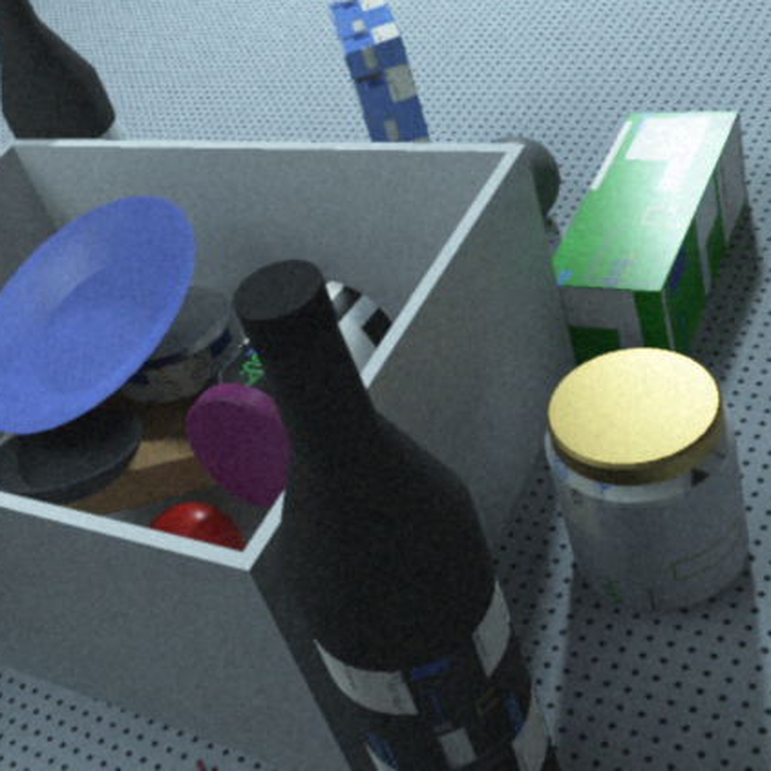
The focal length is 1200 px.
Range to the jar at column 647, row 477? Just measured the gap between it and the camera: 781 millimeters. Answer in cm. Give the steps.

Distance from the camera = 78.1 cm, as given
There's nothing to calculate: the depth is 78.1 cm.
